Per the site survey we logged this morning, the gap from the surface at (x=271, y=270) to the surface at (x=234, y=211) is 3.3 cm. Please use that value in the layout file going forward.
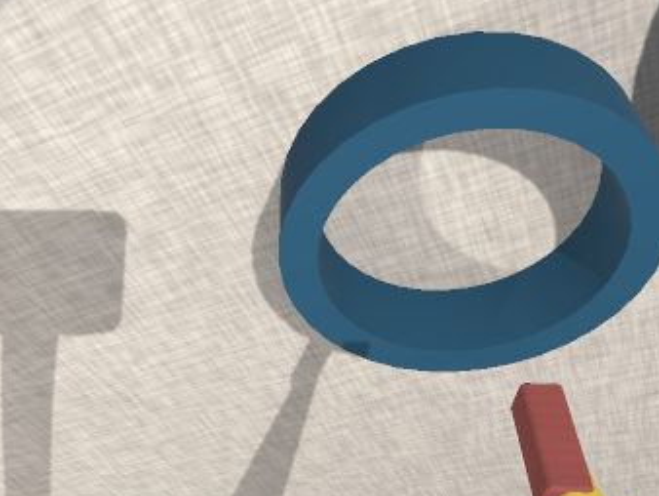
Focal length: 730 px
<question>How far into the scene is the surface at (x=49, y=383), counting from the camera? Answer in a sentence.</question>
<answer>Measured from the camera, the surface at (x=49, y=383) is 33.6 cm away.</answer>
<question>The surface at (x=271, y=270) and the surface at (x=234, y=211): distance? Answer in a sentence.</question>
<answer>Between the surface at (x=271, y=270) and the surface at (x=234, y=211), the distance is 3.3 cm.</answer>
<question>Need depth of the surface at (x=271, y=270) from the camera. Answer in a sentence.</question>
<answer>The distance from the camera to the surface at (x=271, y=270) is 28.8 cm.</answer>
